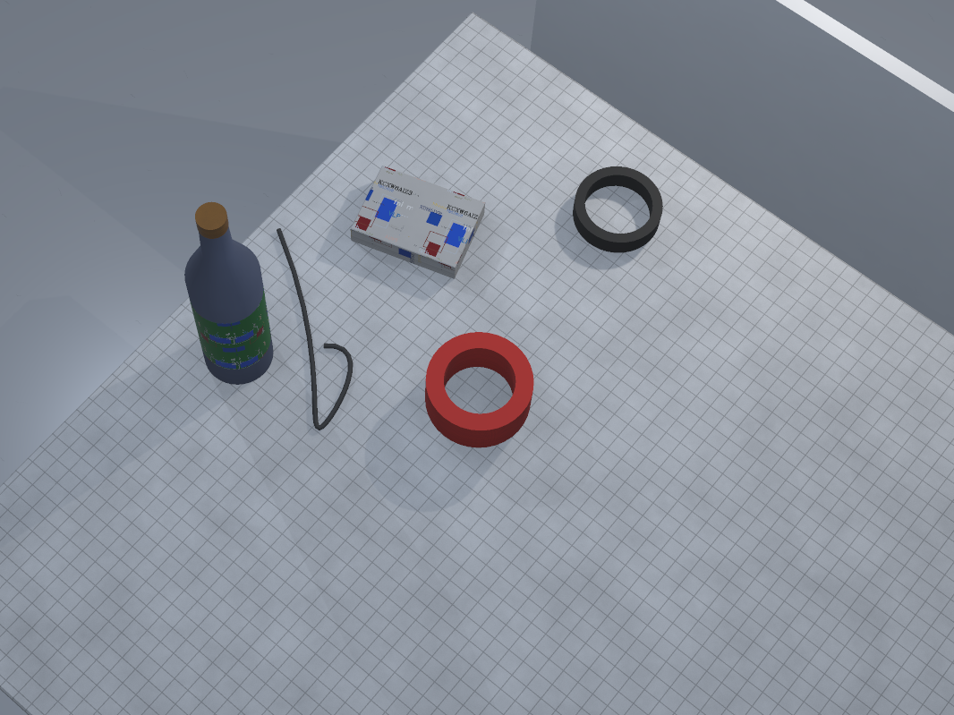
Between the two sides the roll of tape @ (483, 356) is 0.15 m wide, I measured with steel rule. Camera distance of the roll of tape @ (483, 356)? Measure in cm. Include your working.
Physical span = 15.0 cm (given)
Edge pixels: (425, 389), (532, 389)
Apparent span = 532 - 425 = 107 px
Focal length: about 1670 px
Depth = focal length * physical span / apparent span = 1670 * 15.0 / 107 = 234.1 cm
